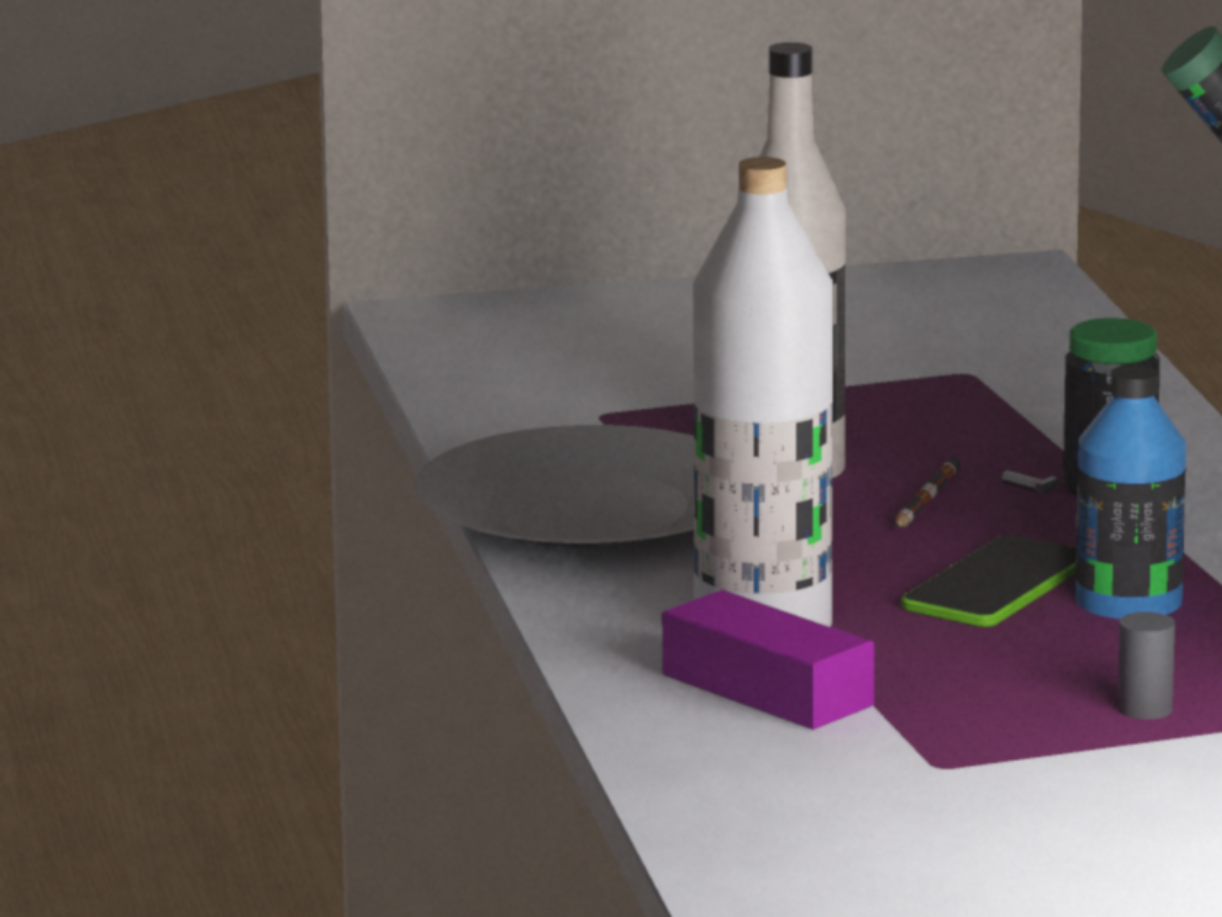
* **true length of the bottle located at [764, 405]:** 0.28 meters.
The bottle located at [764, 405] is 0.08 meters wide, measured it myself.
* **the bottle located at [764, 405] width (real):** 0.08 meters.
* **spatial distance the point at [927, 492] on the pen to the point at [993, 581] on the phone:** 0.16 meters.
